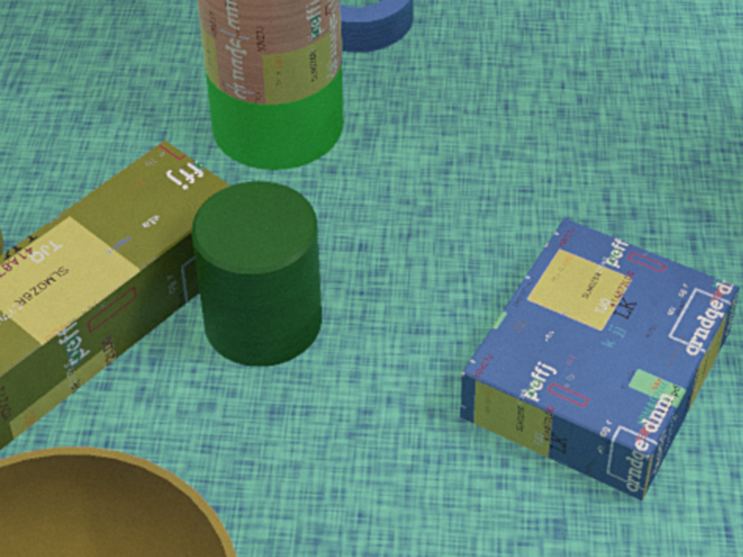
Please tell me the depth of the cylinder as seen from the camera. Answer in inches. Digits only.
22.7
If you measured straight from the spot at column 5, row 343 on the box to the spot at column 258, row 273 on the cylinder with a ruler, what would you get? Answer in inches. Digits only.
3.8
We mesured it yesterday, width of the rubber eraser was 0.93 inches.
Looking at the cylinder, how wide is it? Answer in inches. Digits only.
1.8
